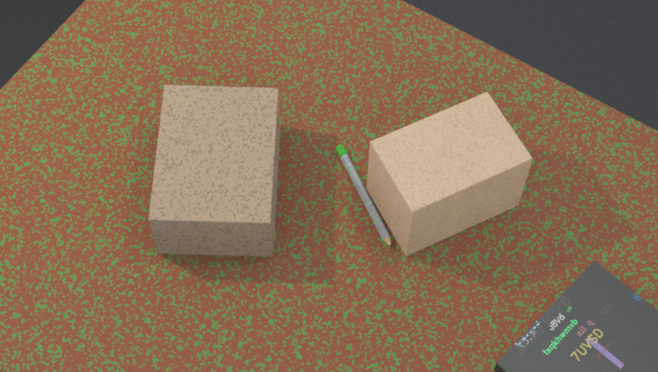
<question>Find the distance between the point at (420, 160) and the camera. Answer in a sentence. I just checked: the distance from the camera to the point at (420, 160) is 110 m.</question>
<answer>About 114.1 centimeters, going by the photo. Is 110 m a typo?</answer>
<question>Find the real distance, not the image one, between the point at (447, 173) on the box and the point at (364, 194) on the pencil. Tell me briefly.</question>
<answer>Somewhere around 11.9 centimeters.</answer>
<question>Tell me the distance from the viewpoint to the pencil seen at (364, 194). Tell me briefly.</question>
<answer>Maybe 122.3 centimeters.</answer>
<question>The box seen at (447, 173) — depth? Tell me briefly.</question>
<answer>Depth: 113.5 centimeters.</answer>
